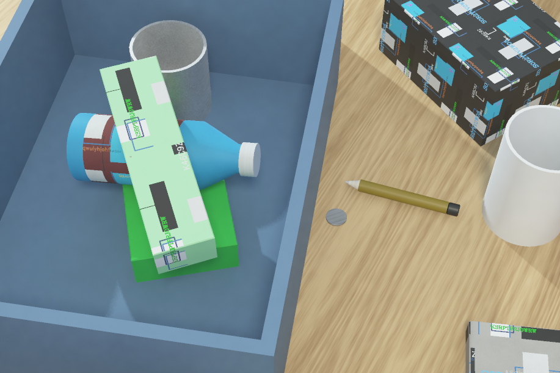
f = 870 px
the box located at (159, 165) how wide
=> 5 centimeters
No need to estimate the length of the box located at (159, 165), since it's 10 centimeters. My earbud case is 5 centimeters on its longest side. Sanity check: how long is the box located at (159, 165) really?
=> 10 centimeters
